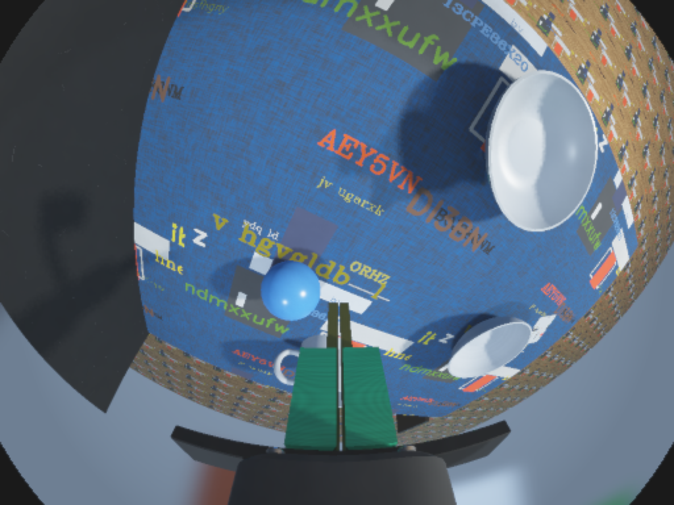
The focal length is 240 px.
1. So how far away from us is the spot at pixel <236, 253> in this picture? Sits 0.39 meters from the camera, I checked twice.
0.39 meters
